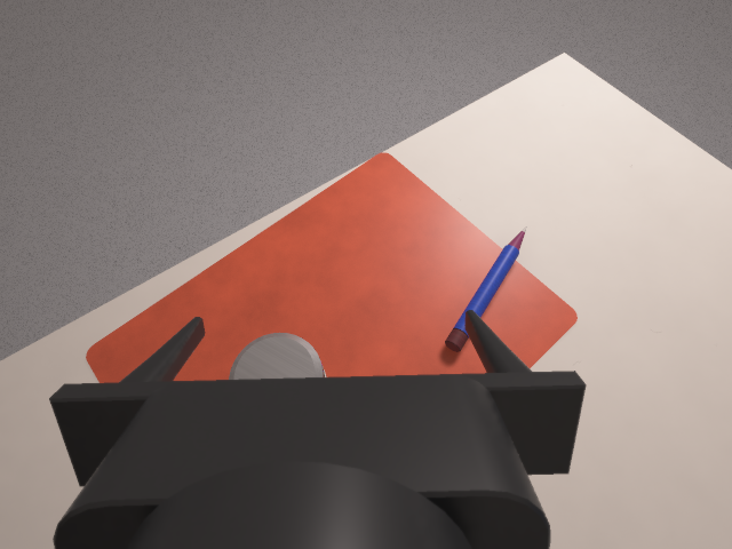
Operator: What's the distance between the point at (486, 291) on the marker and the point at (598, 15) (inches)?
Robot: 91.9
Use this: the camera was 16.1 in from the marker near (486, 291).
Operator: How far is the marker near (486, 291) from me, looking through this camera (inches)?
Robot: 16.1
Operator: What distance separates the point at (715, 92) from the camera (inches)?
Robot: 74.8
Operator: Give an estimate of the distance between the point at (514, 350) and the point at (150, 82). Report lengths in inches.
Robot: 84.5
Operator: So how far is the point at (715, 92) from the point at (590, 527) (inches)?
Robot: 89.7
